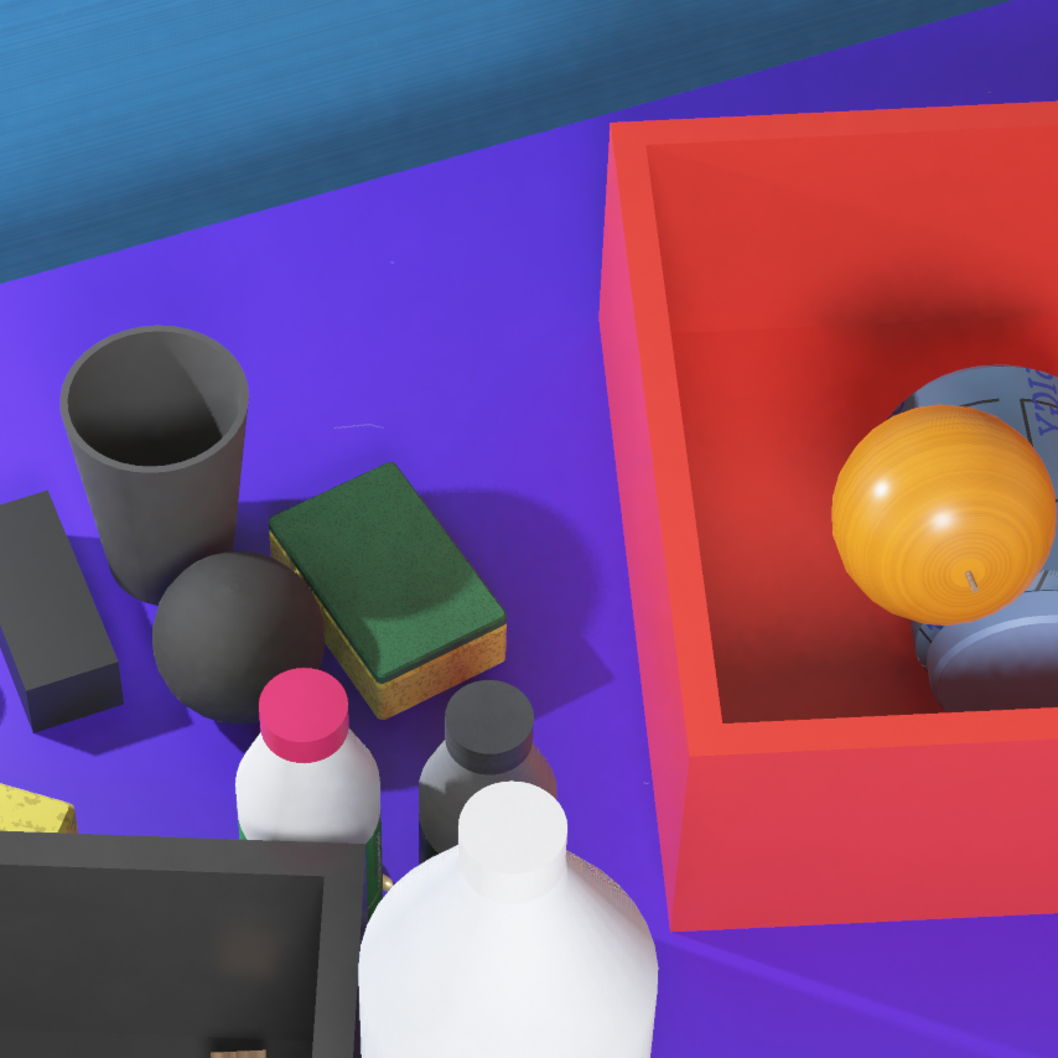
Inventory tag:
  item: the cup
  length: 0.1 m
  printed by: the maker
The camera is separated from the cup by 1.46 m.
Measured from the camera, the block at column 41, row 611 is 1.43 m away.
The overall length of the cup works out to 0.1 m.
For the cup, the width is 0.07 m.
